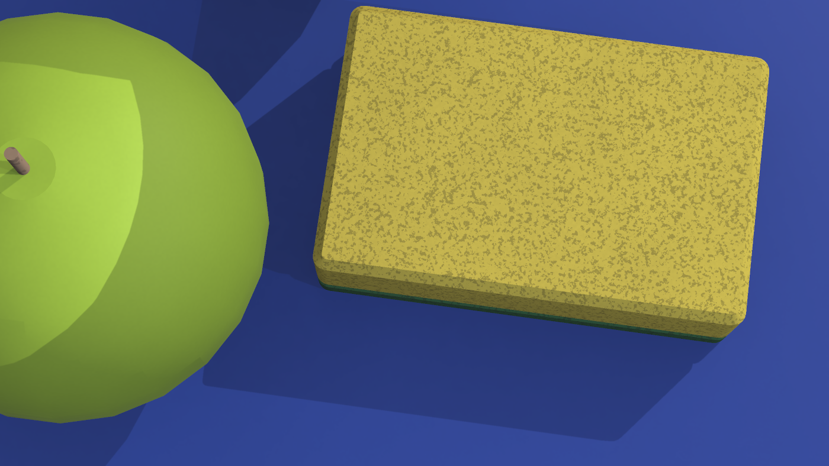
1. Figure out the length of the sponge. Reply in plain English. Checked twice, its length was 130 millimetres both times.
It's 130 millimetres long.
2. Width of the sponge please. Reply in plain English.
90 millimetres wide.
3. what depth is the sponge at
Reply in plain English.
That's 520 millimetres.
